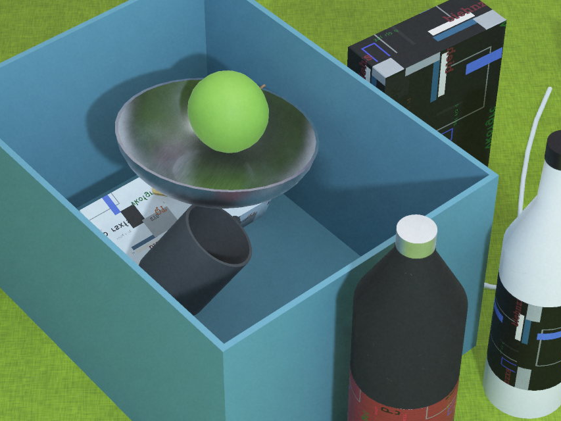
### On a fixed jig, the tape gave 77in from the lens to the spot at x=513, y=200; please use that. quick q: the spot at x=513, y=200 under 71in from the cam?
nope

